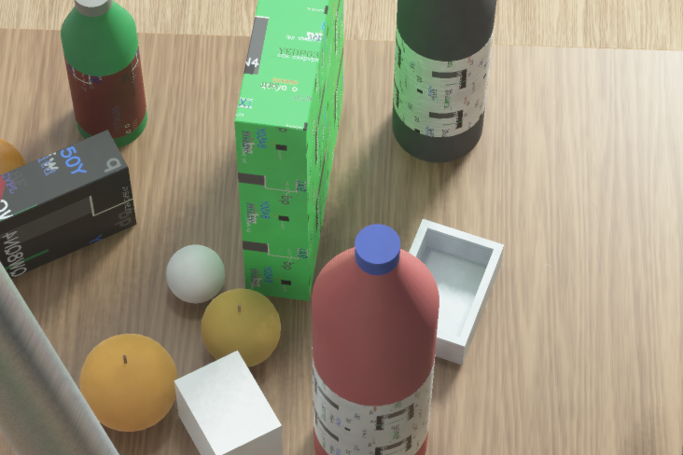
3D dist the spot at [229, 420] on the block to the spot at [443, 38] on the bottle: 0.33 m.
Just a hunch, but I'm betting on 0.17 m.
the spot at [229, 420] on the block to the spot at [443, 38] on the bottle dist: 0.33 m.
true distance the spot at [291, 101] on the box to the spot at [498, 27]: 1.22 m.
